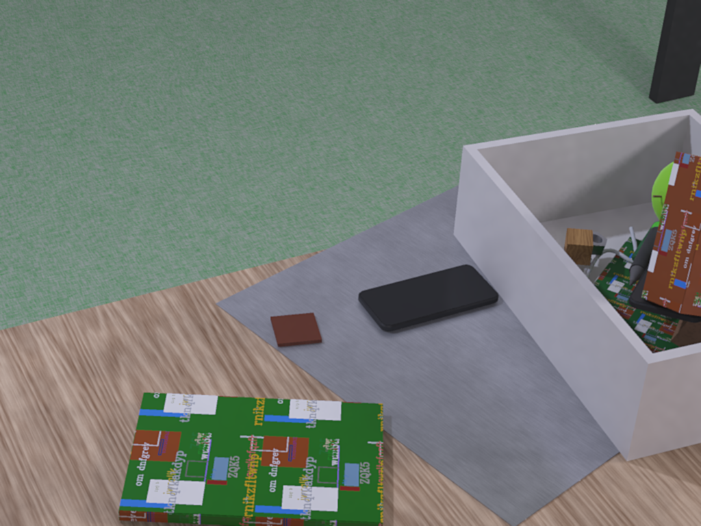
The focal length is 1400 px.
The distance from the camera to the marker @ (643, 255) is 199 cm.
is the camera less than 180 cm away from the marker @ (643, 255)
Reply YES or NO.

NO.

